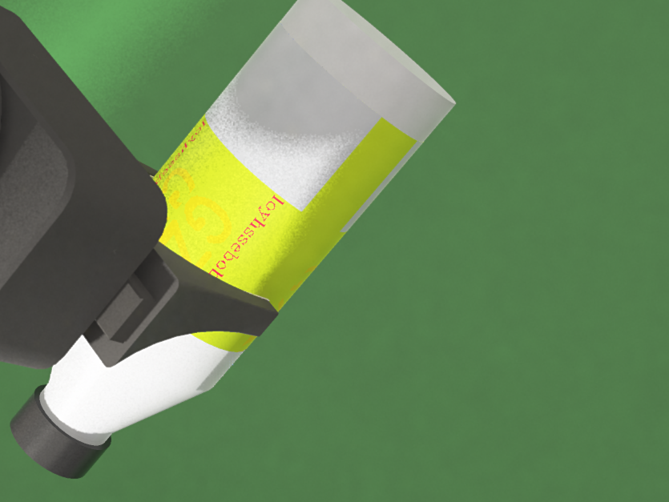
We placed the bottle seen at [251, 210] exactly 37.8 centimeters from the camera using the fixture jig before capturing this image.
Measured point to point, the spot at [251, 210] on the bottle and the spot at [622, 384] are 115.3 centimeters apart.
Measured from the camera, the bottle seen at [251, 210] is 37.8 centimeters away.
